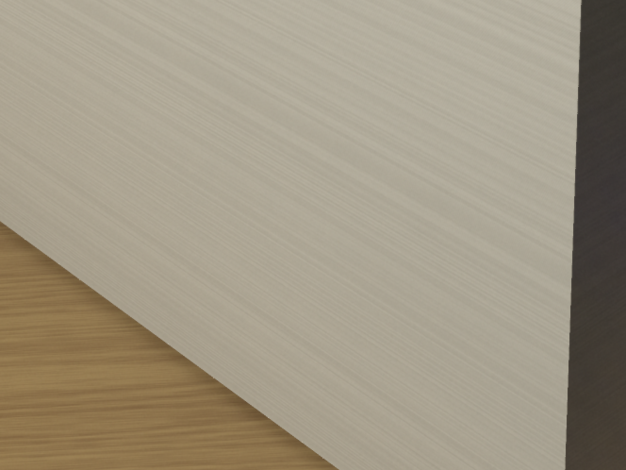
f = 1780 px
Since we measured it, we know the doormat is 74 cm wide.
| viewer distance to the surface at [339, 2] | 33.8 cm. |
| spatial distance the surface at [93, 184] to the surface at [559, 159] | 17.5 cm. |
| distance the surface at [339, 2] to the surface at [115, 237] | 13.9 cm. |
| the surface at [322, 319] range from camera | 39.4 cm. |
